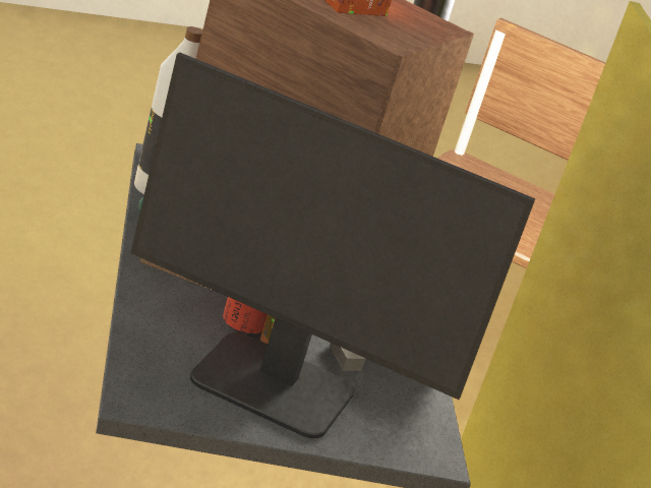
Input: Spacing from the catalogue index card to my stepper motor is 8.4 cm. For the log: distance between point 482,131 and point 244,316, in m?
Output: 3.2 m
